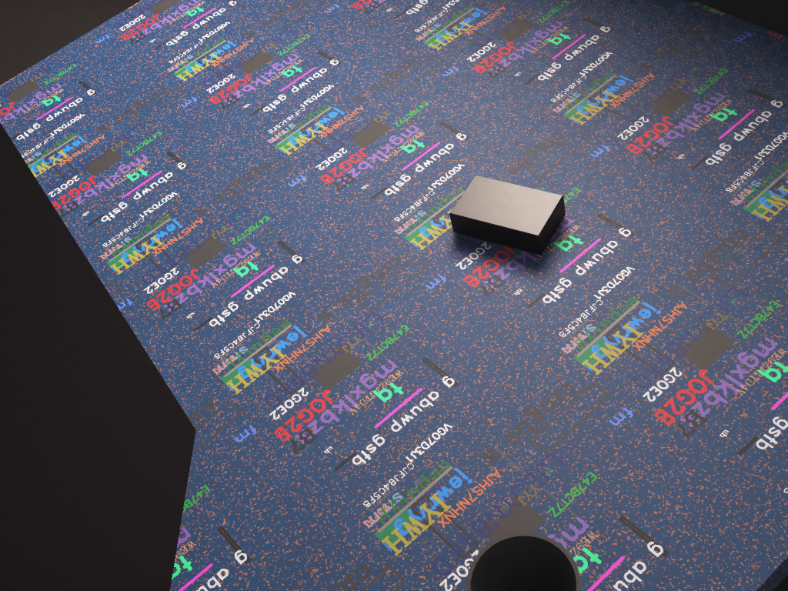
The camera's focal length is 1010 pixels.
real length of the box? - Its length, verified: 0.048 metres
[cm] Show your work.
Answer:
Real size ≈ 4.8 cm (from the question)
No estimate is needed, so the answer is 4.8 cm.
